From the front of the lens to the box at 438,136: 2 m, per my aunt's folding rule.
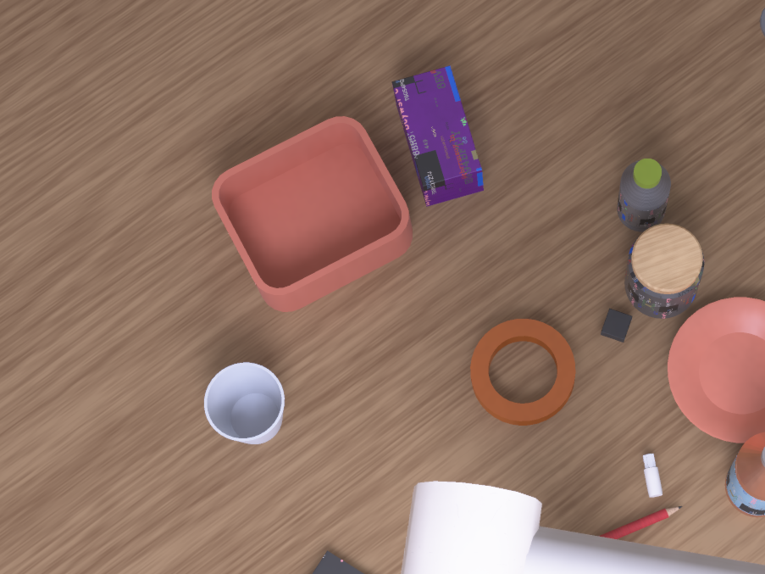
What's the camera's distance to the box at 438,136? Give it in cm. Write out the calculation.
Distance = 200.0 cm (your figure)
No estimate is needed, so the answer is 200.0 cm.
